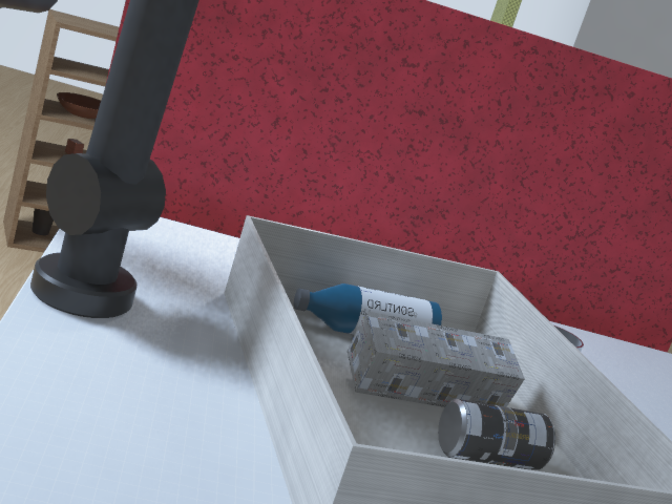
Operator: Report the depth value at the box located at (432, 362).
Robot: 47.2 inches
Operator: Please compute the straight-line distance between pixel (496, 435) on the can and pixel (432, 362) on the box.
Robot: 5.3 inches
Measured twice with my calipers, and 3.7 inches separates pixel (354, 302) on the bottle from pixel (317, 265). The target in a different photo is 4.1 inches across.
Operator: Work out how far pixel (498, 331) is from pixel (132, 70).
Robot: 25.6 inches
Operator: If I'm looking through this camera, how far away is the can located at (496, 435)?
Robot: 42.9 inches
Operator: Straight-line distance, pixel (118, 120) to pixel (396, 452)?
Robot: 20.7 inches
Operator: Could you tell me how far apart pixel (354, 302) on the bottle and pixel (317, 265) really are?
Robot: 3.7 inches
